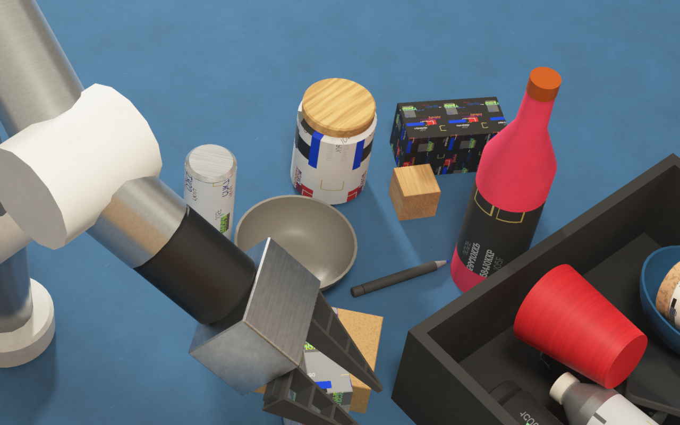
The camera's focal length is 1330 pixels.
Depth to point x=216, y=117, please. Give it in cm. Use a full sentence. The range from the camera to point x=216, y=117 is 158.6 cm.
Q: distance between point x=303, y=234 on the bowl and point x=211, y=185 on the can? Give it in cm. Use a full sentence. The direct distance between point x=303, y=234 on the bowl and point x=211, y=185 on the can works out to 16.3 cm.
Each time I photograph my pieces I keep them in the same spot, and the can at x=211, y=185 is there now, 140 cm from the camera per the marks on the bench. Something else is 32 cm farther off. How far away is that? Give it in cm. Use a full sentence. Going by the figure you gave, it's 172 cm.
